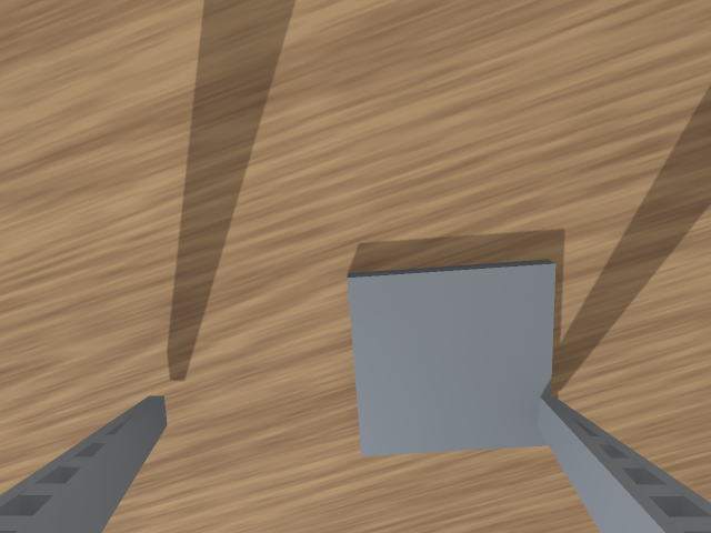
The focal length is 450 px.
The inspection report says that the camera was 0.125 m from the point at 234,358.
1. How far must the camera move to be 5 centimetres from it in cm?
Going by the figure you gave, it's 7.5 centimetres.
